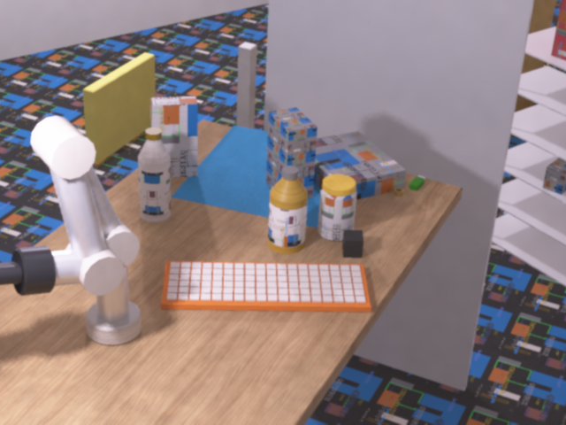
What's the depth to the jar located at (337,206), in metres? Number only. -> 1.91
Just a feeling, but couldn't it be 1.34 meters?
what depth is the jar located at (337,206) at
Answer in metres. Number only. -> 1.91
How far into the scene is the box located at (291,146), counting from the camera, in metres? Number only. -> 2.01
